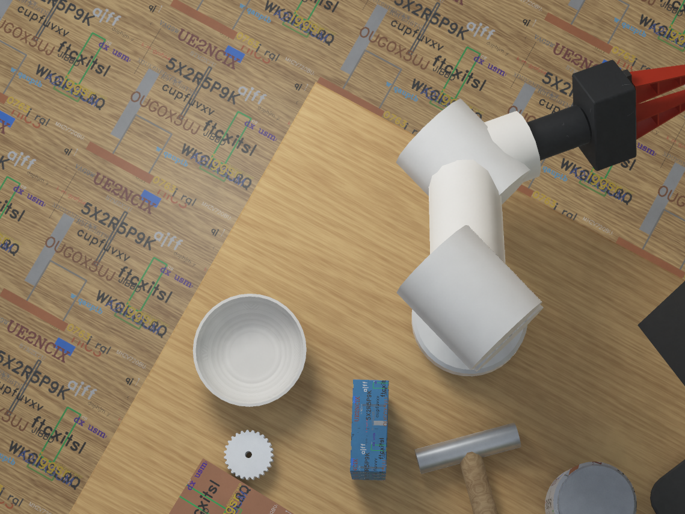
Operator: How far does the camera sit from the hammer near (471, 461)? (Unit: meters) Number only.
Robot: 1.99
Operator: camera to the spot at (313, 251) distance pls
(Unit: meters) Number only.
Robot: 2.06
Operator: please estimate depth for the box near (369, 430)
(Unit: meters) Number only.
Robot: 1.86
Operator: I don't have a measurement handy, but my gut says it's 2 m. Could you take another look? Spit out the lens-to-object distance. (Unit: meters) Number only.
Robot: 1.86
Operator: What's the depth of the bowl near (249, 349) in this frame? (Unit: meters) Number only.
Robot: 2.04
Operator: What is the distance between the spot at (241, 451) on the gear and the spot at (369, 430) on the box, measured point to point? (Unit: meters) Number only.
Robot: 0.2
